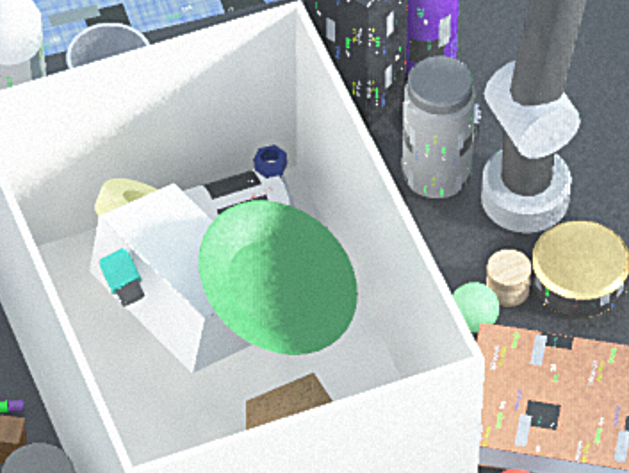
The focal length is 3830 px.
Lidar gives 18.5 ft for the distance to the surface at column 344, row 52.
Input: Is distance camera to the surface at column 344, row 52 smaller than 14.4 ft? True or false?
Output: false
